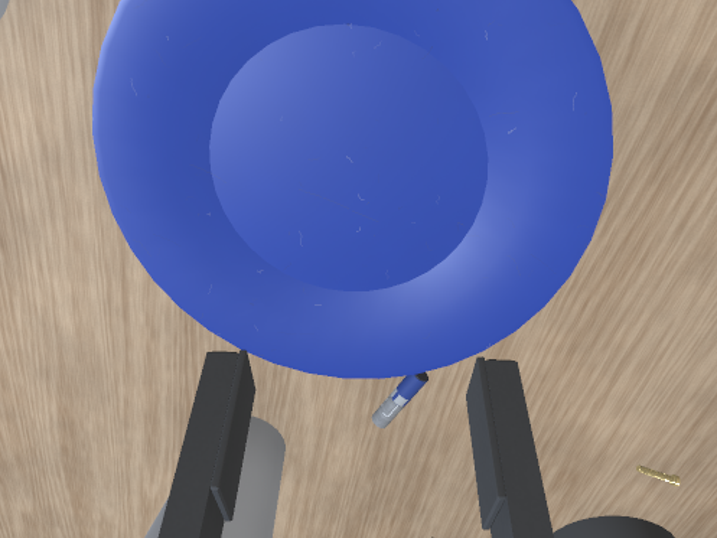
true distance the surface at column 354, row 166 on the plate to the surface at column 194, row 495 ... 170 mm
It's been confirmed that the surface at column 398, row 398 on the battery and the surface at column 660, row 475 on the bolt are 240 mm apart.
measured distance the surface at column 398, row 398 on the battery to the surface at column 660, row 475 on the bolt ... 240 mm
